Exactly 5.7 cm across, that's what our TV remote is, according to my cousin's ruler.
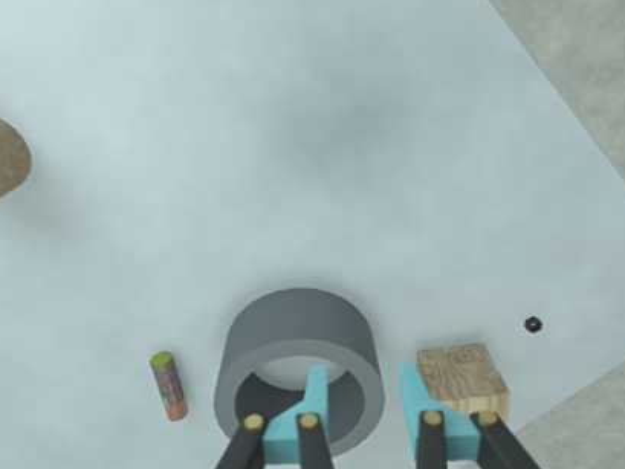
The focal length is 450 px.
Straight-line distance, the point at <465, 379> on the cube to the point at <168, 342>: 19.3 cm.
